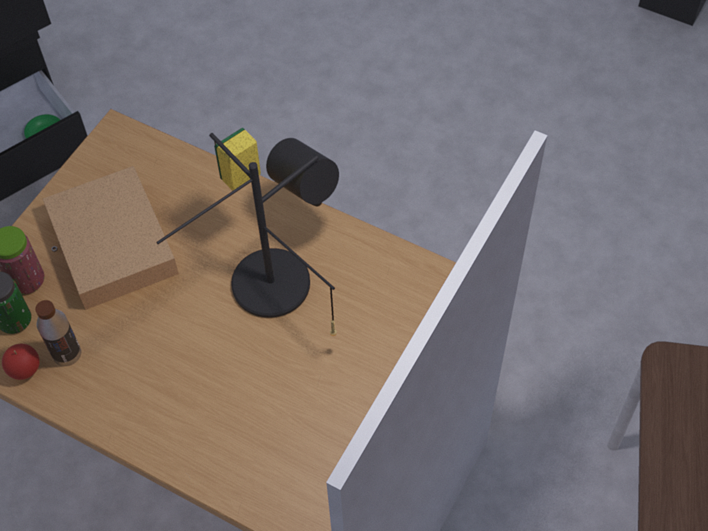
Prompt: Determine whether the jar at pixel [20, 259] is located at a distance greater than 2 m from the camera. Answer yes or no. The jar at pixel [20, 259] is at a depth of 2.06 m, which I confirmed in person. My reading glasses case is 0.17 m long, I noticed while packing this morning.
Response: yes

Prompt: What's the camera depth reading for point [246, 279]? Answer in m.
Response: 2.15

